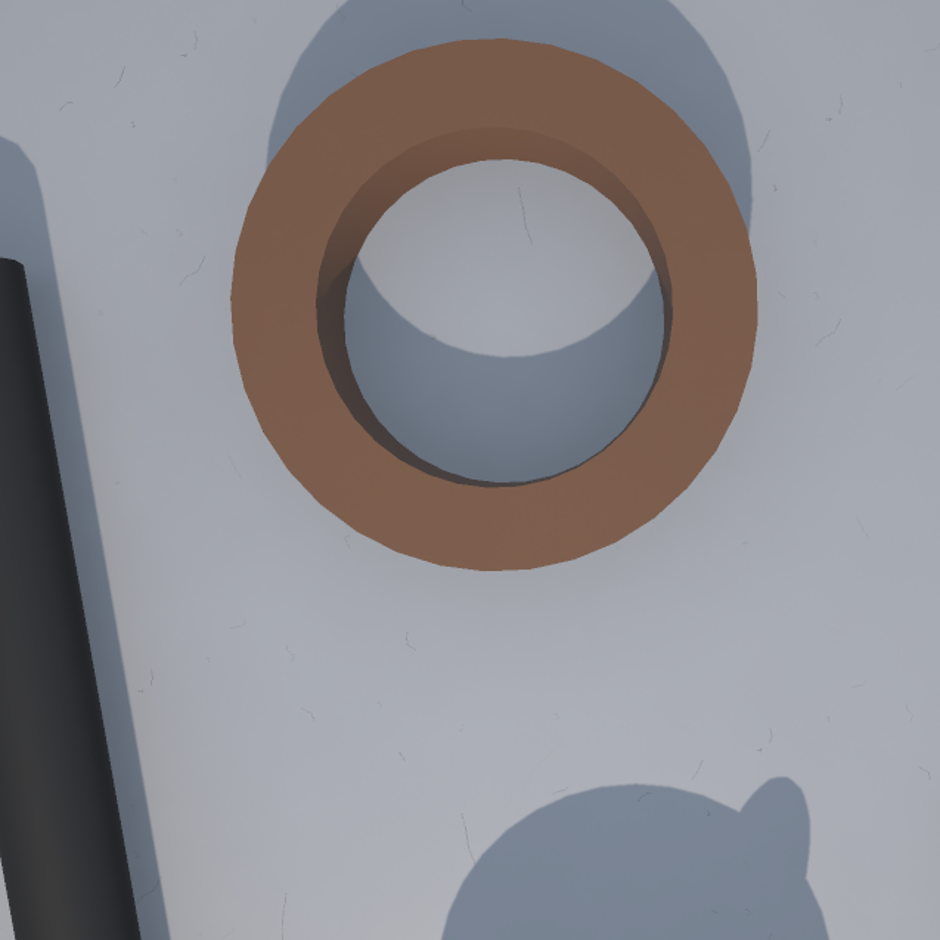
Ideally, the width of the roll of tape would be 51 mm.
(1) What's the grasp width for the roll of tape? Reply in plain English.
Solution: Roughly 111 mm.
